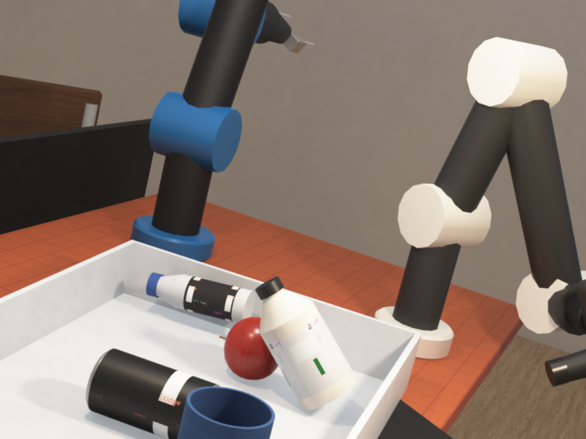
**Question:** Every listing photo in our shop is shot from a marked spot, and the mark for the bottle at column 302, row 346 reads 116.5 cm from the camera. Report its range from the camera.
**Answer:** 116.5 cm.

